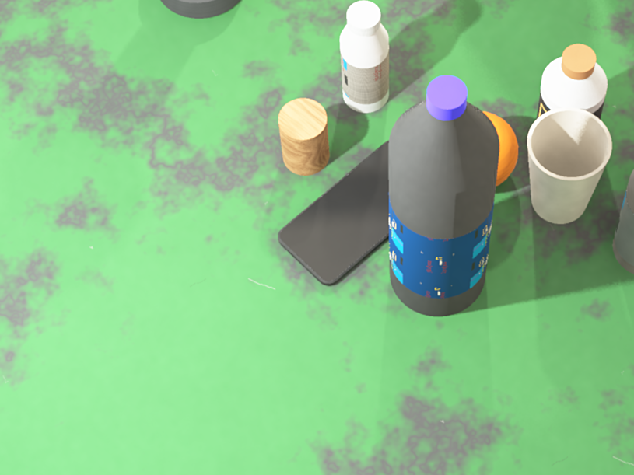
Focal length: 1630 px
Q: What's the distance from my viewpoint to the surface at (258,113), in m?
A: 1.57 m
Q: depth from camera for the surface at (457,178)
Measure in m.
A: 1.25 m
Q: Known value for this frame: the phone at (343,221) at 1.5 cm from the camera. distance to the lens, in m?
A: That 1.5 cm doesn't fit this picture. I'd estimate 1.51 m.
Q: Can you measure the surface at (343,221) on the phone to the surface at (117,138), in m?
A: 0.24 m
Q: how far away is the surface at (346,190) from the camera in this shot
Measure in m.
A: 1.52 m
